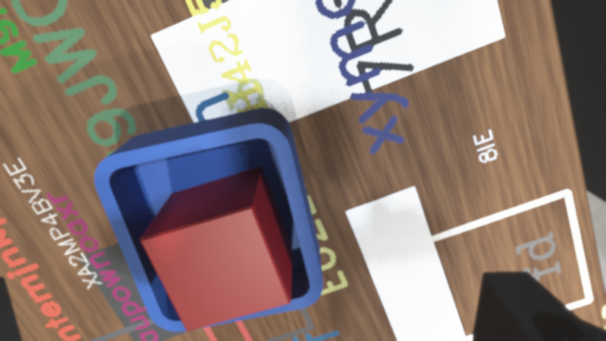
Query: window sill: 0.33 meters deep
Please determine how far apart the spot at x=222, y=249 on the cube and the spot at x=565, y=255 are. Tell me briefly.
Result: Roughly 0.201 meters.
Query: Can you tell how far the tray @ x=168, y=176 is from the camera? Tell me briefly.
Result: Depth: 0.234 meters.
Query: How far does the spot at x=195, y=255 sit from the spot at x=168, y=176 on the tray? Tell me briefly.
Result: The distance is about 0.06 meters.
